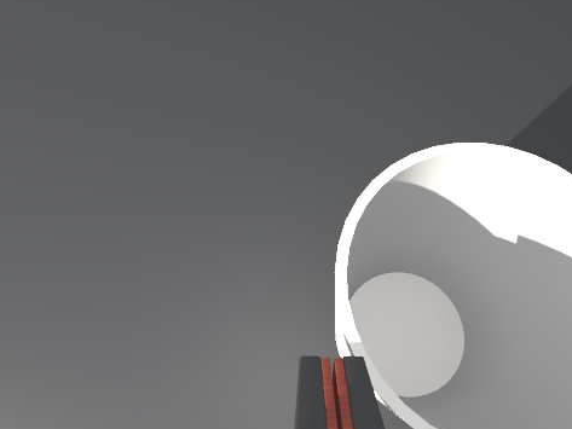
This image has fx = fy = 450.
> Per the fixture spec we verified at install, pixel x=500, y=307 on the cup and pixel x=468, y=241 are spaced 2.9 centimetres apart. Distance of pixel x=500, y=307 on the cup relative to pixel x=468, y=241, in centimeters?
2.9 centimetres
